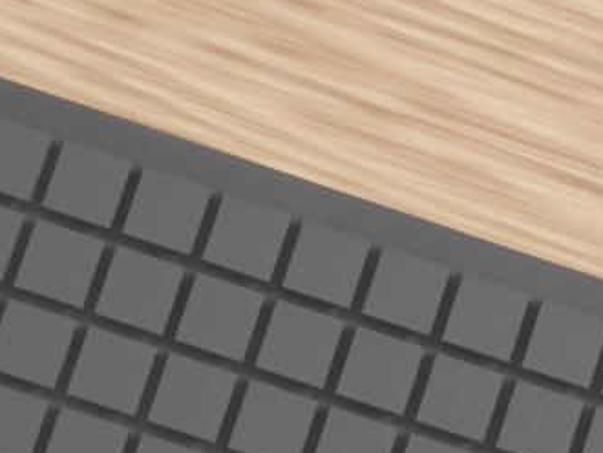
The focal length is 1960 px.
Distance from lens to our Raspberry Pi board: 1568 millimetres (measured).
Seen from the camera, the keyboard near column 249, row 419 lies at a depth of 439 millimetres.
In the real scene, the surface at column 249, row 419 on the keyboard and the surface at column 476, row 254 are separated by 64 millimetres, point to point.
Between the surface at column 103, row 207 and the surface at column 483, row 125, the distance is 92 millimetres.
